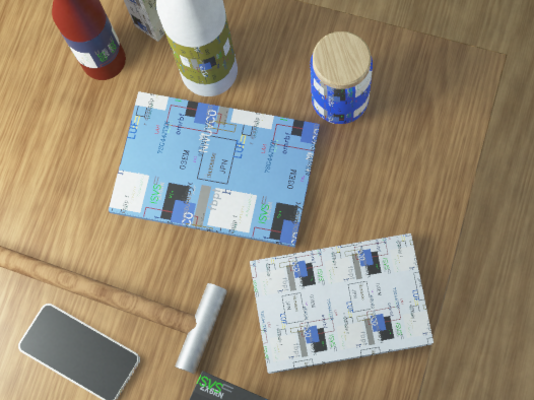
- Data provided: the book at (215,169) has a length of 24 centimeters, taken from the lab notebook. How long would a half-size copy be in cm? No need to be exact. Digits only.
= 12
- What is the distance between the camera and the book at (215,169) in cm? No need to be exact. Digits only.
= 118
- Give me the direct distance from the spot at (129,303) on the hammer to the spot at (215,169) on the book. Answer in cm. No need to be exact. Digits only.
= 20
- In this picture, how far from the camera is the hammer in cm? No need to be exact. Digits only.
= 113
